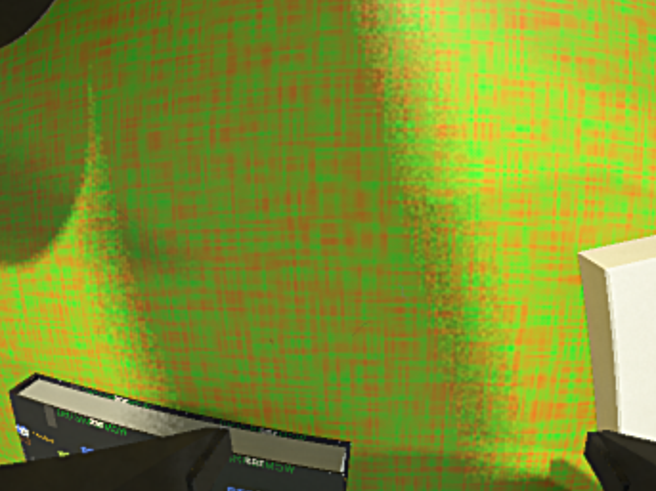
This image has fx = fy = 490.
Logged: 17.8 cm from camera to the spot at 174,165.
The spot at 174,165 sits 17.8 cm from the camera.
